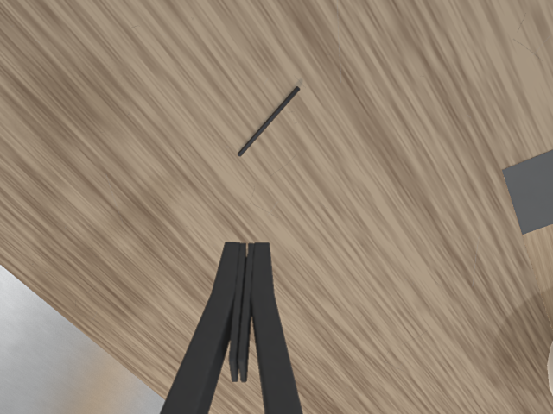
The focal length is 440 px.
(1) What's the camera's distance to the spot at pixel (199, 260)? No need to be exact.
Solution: The spot at pixel (199, 260) sits 33 cm from the camera.
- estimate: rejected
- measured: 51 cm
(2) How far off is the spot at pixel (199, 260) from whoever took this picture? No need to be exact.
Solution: The distance between the lens and the spot at pixel (199, 260) is 51 cm.
